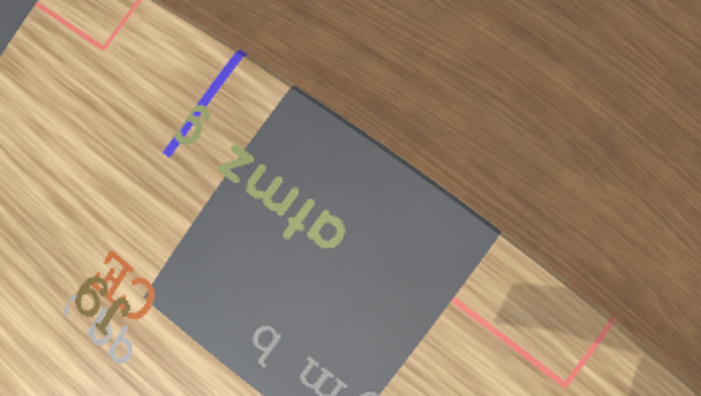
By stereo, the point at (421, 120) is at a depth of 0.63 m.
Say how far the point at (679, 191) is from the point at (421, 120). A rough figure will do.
Approx. 0.31 m
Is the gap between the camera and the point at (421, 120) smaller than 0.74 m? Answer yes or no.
Yes
